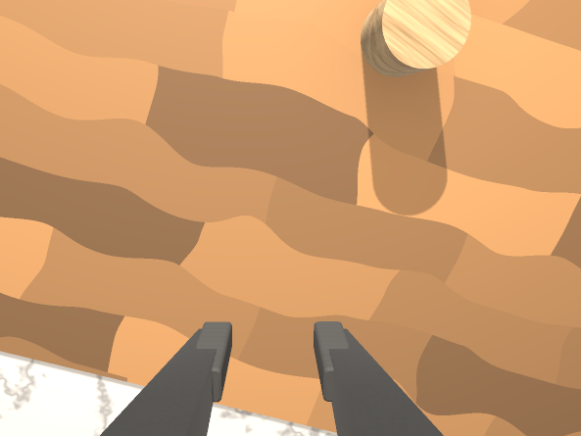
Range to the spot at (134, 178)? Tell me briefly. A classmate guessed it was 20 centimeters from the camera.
The distance from the camera to the spot at (134, 178) is 22 centimeters.
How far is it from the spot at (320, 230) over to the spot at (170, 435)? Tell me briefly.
Taking depth into account, the spot at (320, 230) and the spot at (170, 435) are 17 centimeters apart.
